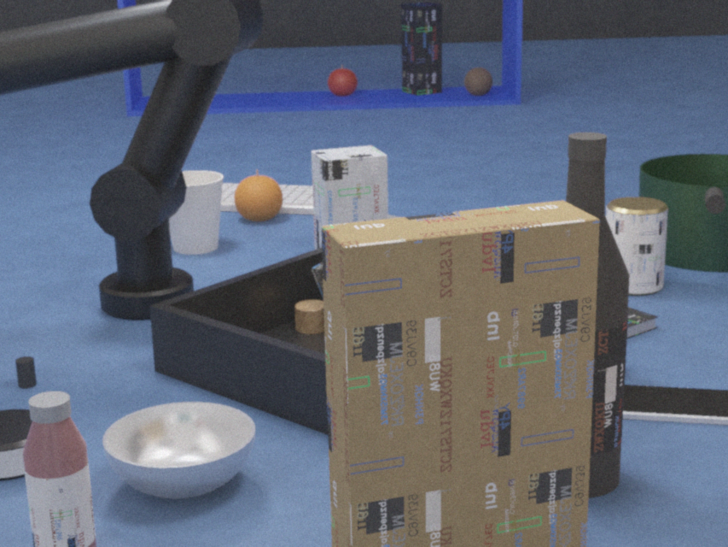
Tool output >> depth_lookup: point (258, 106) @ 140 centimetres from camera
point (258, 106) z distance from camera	140 centimetres.
